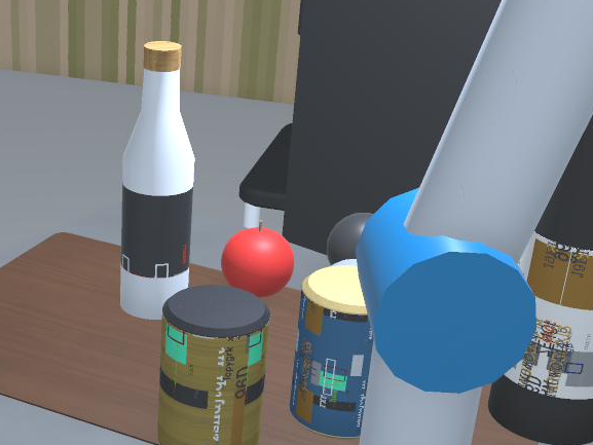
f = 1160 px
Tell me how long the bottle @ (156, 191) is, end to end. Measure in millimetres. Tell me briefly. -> 236 mm end to end.
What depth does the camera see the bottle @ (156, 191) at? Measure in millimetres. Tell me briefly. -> It's roughly 954 mm from the lens.
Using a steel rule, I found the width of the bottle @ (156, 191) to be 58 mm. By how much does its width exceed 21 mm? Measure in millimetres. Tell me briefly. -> It works out to 37 mm.
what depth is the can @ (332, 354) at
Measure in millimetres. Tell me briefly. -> It's 817 mm away.
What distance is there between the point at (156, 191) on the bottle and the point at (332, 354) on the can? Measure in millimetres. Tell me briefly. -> Straight line: 226 mm.
